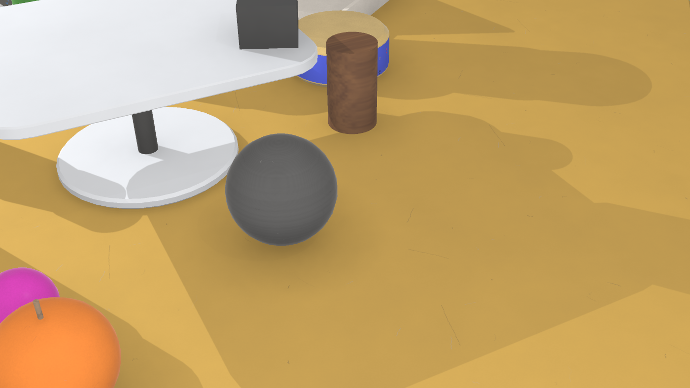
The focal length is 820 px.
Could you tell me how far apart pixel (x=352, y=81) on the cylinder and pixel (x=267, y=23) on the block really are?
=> ~10.1 cm
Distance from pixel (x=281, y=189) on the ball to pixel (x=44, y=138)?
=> ~24.2 cm
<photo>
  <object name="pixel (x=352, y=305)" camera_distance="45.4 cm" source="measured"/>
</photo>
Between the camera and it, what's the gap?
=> 45.4 cm
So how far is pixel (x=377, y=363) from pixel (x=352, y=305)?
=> ~4.6 cm
